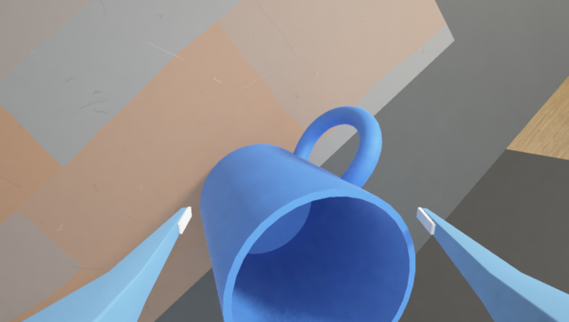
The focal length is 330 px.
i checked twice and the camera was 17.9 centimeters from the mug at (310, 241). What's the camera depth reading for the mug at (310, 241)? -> 17.9 centimeters
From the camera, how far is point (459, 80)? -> 21.4 centimeters
